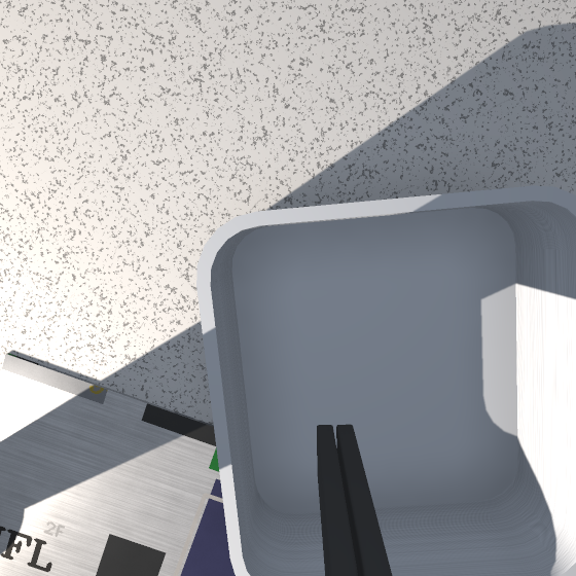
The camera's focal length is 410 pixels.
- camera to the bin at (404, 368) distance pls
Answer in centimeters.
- 26.4 cm
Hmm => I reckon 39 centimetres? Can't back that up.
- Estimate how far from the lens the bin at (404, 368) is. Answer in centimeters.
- 26.4 cm
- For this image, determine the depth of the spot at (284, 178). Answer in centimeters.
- 25.4 cm
